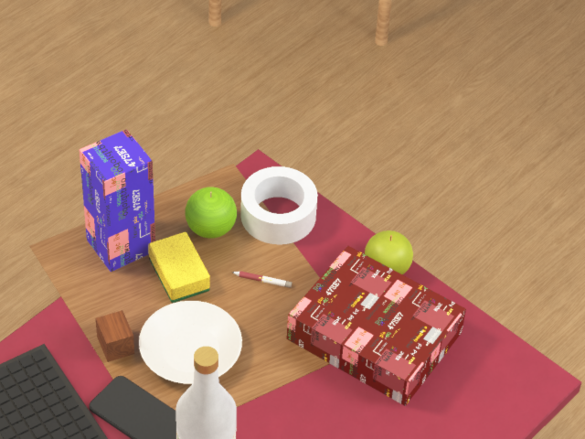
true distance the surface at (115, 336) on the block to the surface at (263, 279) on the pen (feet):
0.8
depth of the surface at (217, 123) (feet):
11.9
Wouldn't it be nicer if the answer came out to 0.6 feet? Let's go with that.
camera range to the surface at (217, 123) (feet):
11.9
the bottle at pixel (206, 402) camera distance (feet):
6.8
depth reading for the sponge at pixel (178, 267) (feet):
8.1
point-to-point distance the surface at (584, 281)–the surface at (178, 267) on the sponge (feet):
3.9
